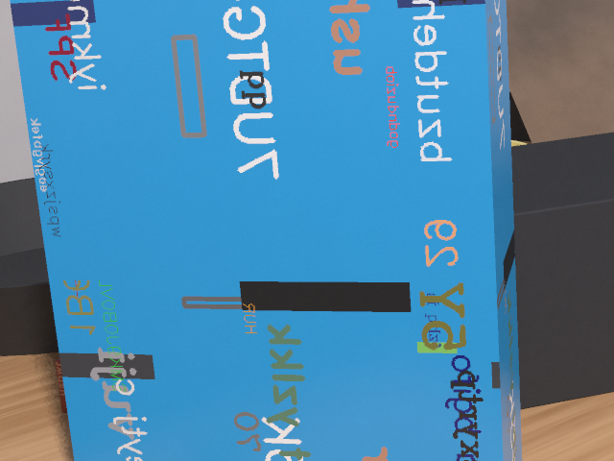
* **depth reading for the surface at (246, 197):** 43.5 cm
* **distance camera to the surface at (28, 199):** 86.1 cm
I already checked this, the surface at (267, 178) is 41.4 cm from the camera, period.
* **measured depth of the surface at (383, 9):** 38.9 cm
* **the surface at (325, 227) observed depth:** 41.4 cm
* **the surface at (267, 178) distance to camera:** 41.4 cm
